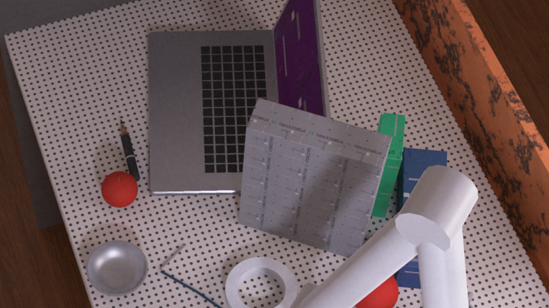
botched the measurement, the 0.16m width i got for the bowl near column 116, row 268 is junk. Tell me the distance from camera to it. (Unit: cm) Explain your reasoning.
Actual span ≈ 9.8 cm
Endpoints: (86, 268), (147, 268)
Span in pixels = 147 - 86 = 61 px
Focal length ≈ 1240 px
Depth = focal length · actual span / span in pixels = 1240 · 9.8 / 61 = 199.2 cm
